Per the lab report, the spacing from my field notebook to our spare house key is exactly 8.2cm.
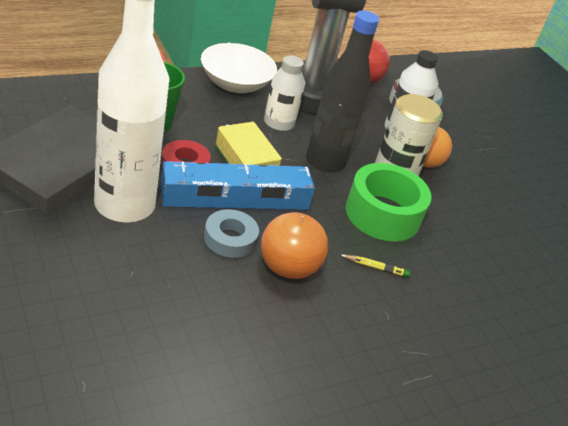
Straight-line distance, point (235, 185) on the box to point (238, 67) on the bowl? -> 34.2cm
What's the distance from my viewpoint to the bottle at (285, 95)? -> 108.6cm
